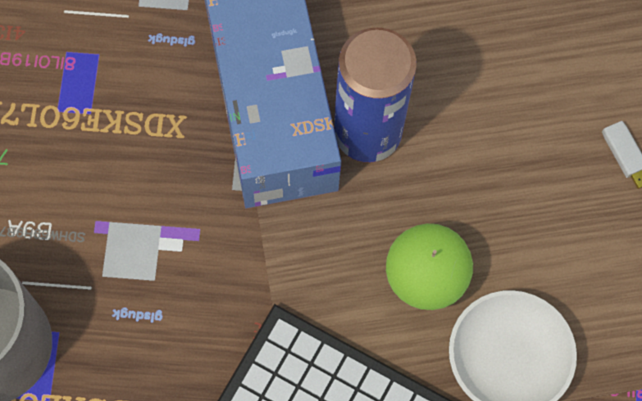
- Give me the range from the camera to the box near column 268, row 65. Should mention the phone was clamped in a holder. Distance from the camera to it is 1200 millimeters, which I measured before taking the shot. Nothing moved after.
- You said it's 1200 millimeters.
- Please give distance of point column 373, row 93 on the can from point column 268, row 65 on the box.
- It comes to 140 millimeters.
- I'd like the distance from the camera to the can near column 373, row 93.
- It's 1103 millimeters away.
